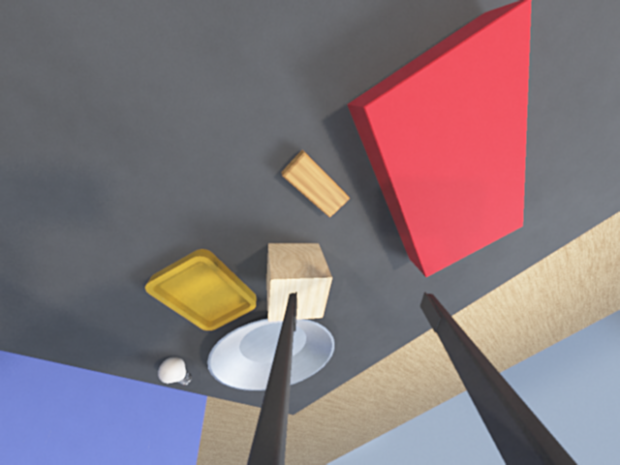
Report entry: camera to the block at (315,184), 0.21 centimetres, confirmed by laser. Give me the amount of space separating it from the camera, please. That 0.21 centimetres doesn't fit this picture. I'd estimate 19 centimetres.
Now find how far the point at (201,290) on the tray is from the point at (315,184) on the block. 16.4 centimetres.
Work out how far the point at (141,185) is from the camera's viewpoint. 17.6 centimetres.
